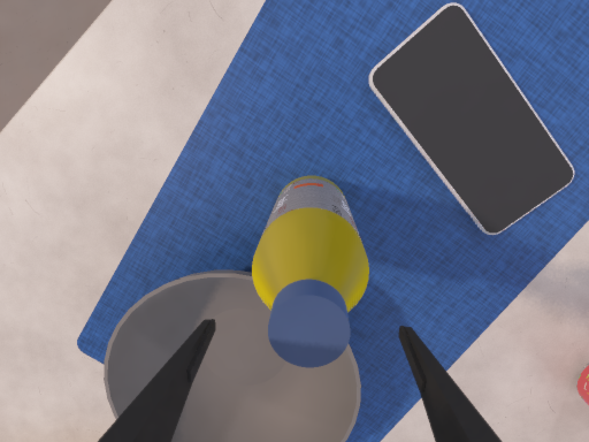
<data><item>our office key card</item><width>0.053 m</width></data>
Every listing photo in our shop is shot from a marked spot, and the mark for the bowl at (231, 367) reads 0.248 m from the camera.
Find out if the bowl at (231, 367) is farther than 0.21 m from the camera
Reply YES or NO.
YES
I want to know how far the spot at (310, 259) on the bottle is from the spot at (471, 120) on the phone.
0.135 m
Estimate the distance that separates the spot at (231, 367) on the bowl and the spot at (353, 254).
0.163 m
